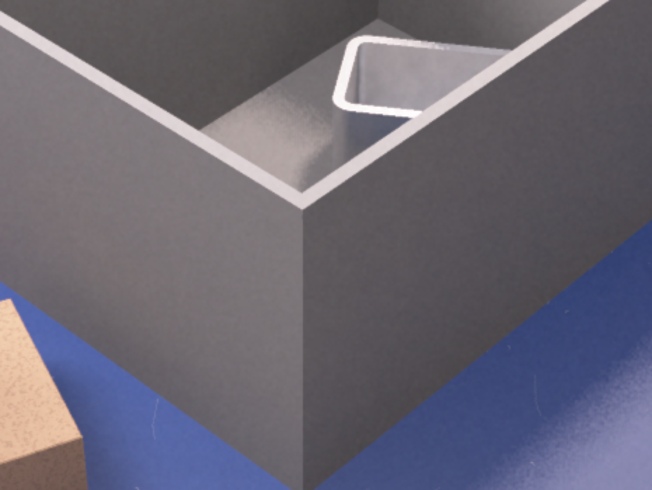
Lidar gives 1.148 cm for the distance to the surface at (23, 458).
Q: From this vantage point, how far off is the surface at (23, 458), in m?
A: It looks closer to 1.148 meters, so I'd double-check that 1.148 cm.
